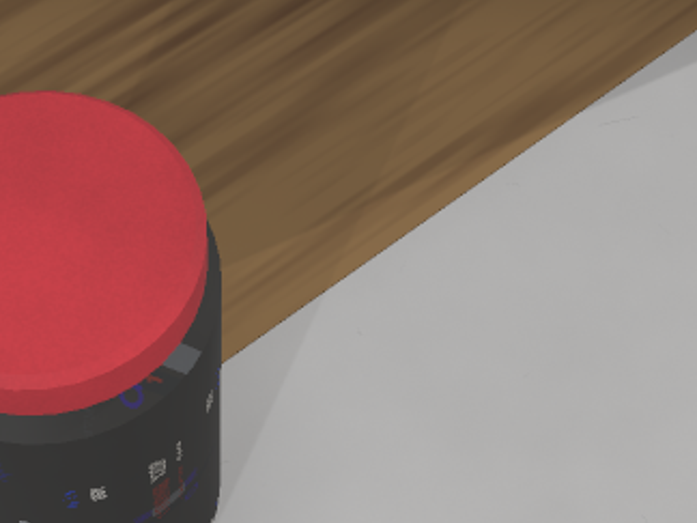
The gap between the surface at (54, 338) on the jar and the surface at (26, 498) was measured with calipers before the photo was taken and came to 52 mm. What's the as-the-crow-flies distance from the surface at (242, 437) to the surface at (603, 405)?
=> 101 mm
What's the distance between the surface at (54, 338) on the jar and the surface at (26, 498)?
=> 52 mm
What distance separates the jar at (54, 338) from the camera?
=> 244 mm
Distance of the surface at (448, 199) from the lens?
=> 429 mm
